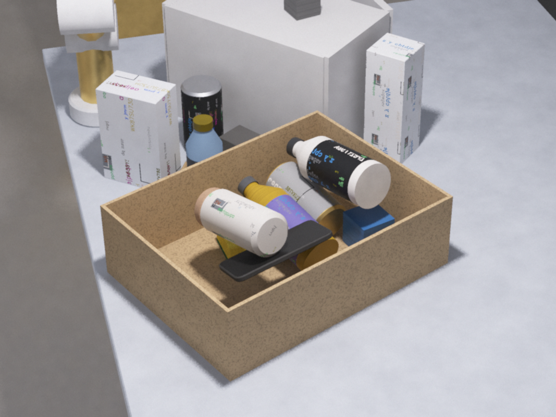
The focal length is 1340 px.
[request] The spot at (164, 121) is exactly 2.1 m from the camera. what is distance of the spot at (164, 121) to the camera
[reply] 2.1 m
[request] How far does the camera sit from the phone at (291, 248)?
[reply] 1.85 m
